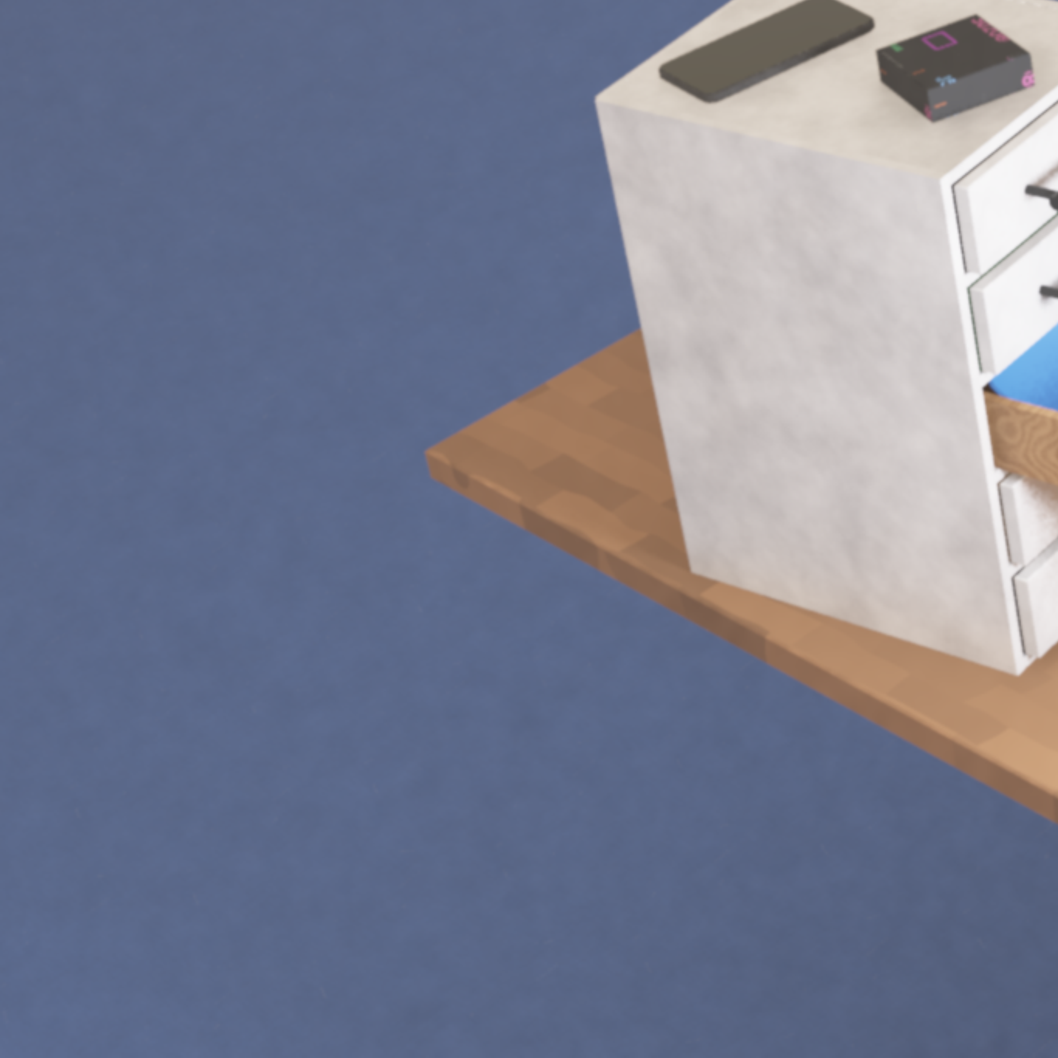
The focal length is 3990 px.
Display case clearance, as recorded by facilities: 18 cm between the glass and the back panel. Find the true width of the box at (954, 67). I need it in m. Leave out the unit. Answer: 0.09
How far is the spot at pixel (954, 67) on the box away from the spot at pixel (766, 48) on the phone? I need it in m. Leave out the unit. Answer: 0.17
